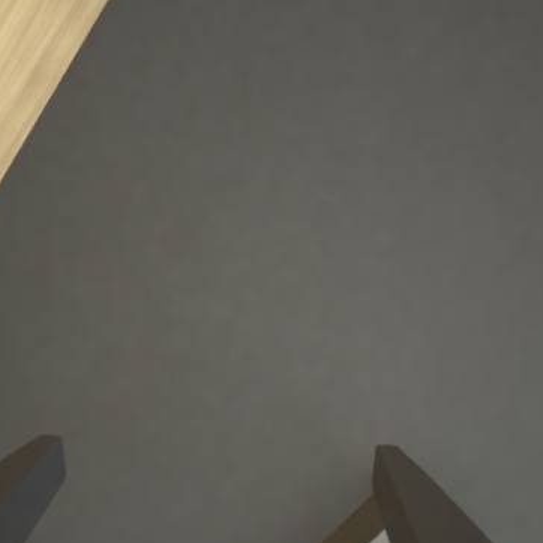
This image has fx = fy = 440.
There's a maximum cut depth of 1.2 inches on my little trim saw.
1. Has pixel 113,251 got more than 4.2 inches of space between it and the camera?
Yes
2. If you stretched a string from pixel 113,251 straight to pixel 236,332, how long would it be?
Somewhere around 1.7 inches.
